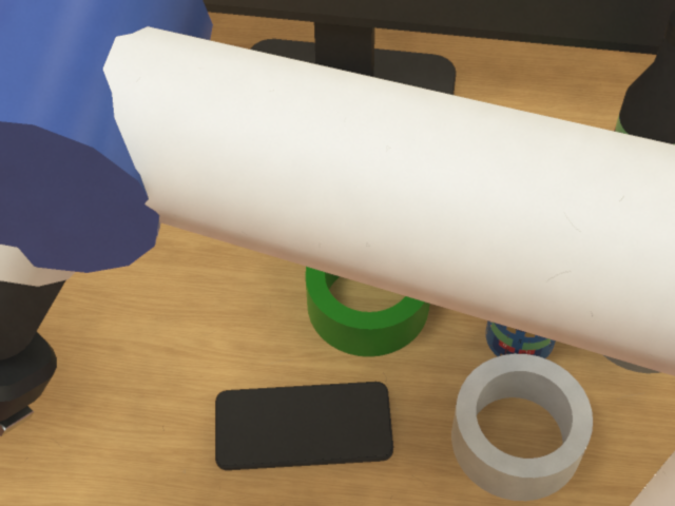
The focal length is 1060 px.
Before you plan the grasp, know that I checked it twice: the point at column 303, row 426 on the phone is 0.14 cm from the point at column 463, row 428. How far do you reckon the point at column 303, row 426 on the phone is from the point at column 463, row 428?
0.14 cm can't be right. It looks like about 0.135 meters.
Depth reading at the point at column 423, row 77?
1.093 meters.
